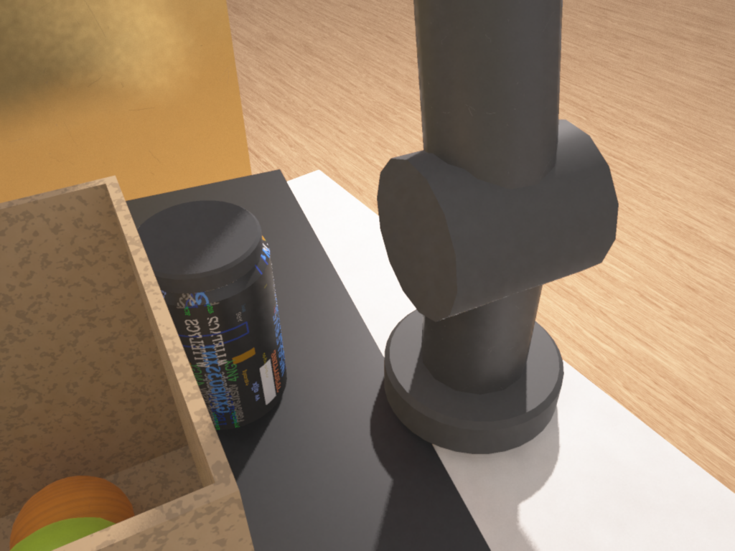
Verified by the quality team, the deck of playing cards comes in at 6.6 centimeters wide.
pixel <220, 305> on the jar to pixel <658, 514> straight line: 31 centimeters
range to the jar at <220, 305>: 40 centimeters
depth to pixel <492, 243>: 35.2 centimeters
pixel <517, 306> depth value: 40.8 centimeters
